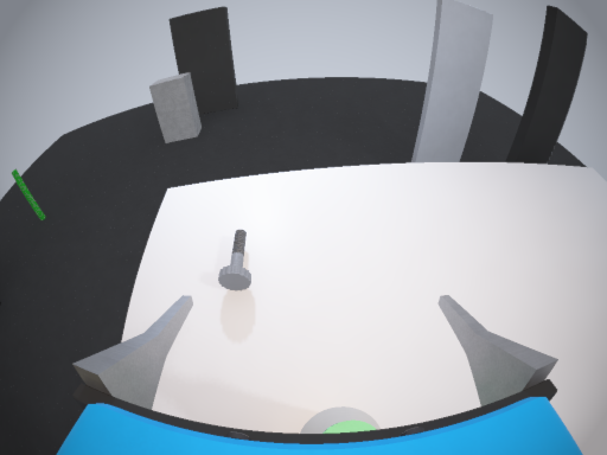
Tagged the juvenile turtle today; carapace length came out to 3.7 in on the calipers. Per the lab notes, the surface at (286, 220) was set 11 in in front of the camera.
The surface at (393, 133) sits 65 in from the camera.
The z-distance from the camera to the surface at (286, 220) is 11 in.
